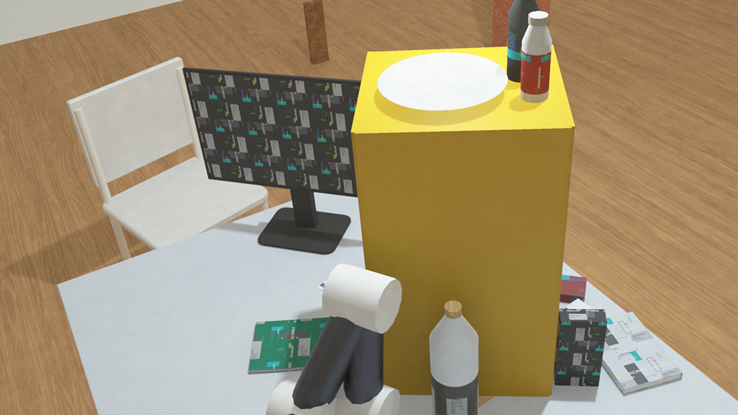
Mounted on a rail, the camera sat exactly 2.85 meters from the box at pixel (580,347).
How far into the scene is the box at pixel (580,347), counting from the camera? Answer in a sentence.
That's given as 2.85 meters.
